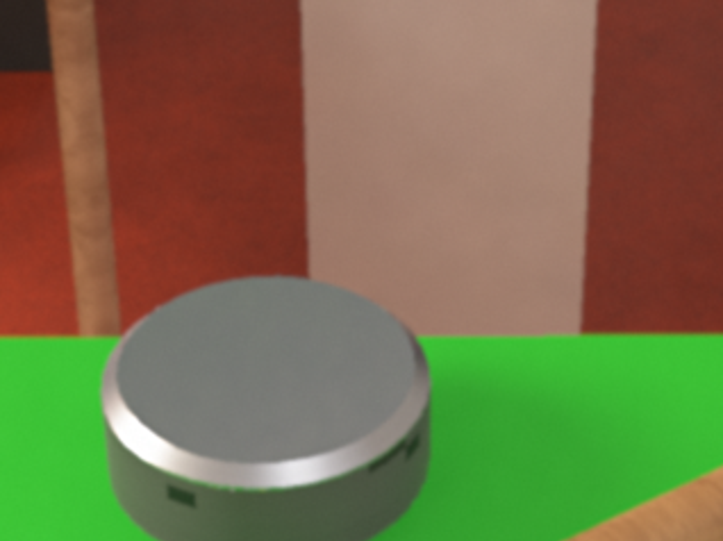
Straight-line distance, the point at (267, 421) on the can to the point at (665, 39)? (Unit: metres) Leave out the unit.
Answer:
1.63
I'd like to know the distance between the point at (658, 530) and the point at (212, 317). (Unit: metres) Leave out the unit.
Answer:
0.13
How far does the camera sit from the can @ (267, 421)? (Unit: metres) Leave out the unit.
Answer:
0.6
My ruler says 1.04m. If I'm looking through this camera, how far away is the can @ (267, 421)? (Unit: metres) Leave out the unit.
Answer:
1.04
